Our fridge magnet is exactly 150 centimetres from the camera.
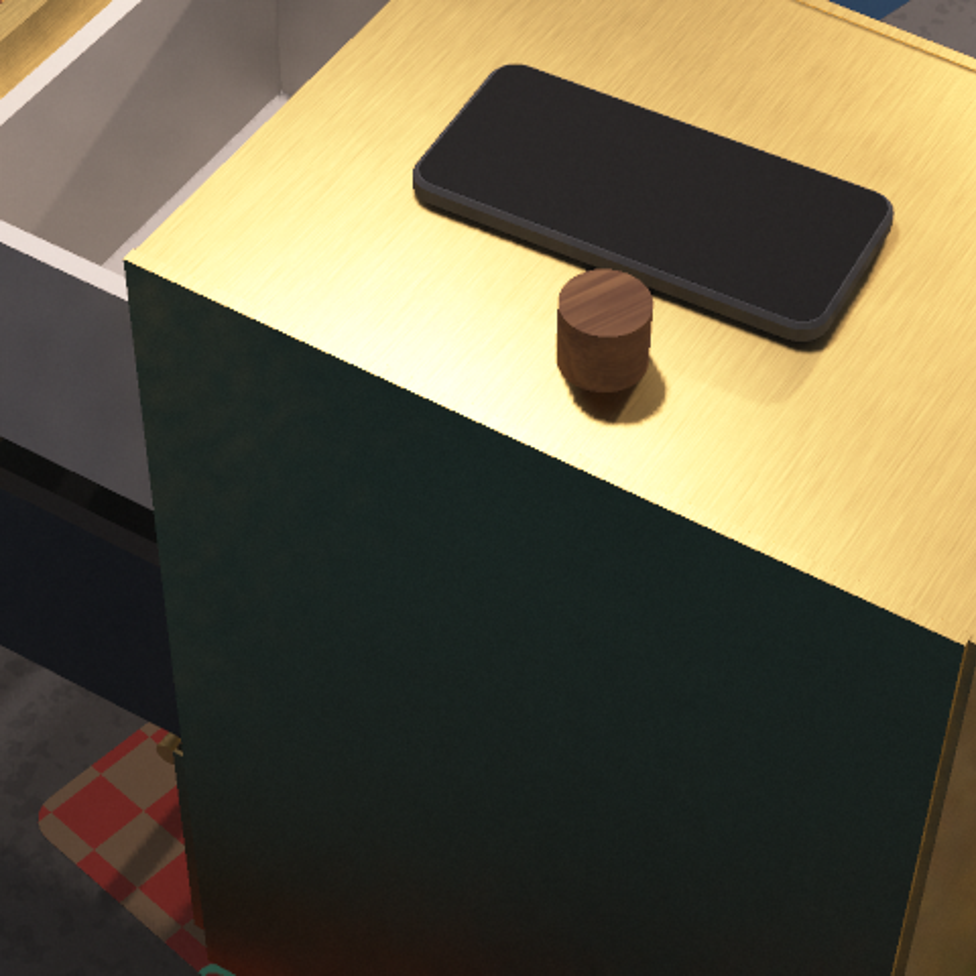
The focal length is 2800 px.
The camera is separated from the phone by 87 centimetres.
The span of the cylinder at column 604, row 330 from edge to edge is 3 centimetres.
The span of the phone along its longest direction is 14 centimetres.
